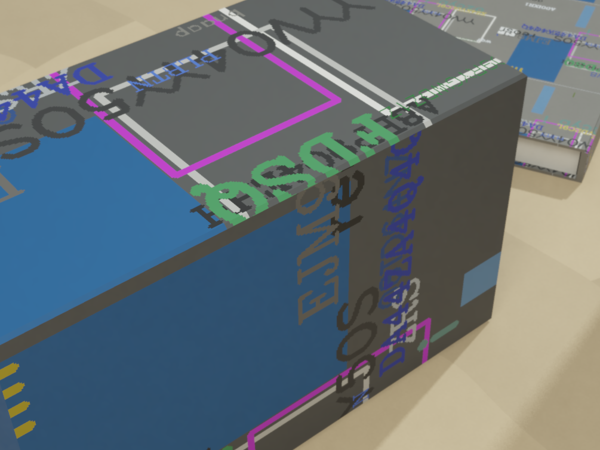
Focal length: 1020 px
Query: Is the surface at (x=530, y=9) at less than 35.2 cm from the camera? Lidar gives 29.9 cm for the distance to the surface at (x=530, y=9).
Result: Yes
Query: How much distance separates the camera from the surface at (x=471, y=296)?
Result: 20.4 cm
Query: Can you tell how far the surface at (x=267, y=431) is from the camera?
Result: 18 cm
